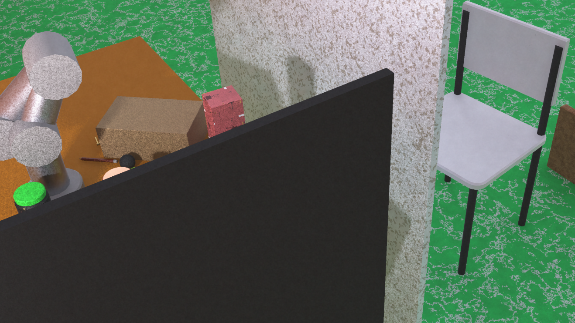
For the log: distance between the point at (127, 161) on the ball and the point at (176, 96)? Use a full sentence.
Taking depth into account, the point at (127, 161) on the ball and the point at (176, 96) are 34 centimetres apart.

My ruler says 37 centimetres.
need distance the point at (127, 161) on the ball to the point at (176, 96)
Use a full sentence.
Taking depth into account, the point at (127, 161) on the ball and the point at (176, 96) are 37 centimetres apart.

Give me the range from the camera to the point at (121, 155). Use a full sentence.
The scene depth at the point at (121, 155) is 188 centimetres.

